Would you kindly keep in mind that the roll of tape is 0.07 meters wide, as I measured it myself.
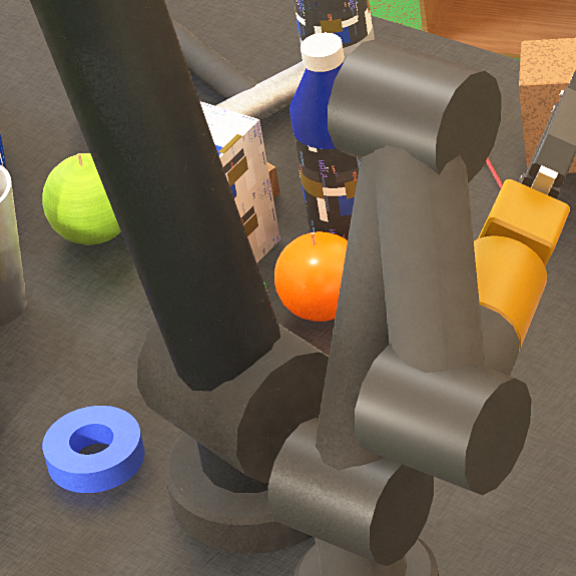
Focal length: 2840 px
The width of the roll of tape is 0.07 meters.
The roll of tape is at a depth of 2.01 meters.
